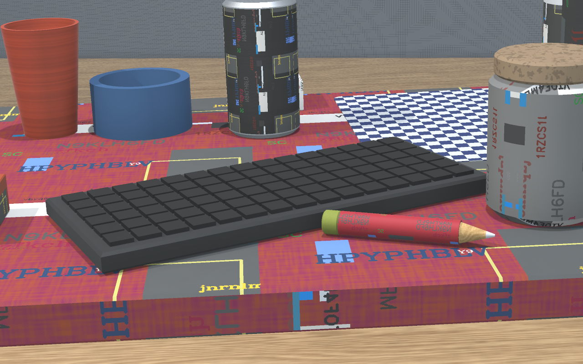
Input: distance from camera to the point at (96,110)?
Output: 988 mm
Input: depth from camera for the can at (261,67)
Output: 946 mm
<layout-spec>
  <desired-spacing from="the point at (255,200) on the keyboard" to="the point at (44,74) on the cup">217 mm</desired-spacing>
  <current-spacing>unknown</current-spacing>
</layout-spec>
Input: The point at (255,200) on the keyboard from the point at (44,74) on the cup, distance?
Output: 311 mm
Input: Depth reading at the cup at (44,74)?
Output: 967 mm
